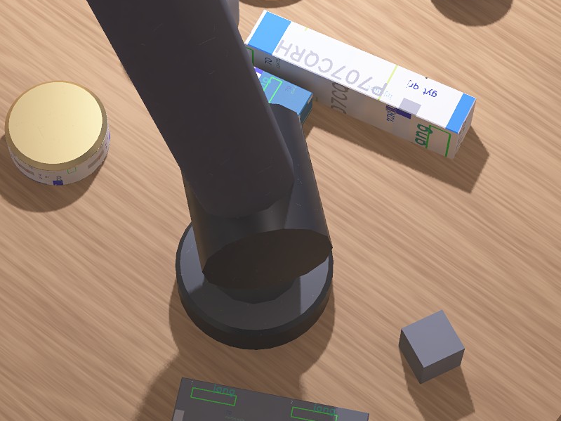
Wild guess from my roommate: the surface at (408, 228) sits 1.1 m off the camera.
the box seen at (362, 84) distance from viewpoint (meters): 1.4
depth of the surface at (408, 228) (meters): 1.4
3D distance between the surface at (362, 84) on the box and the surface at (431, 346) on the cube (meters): 0.2
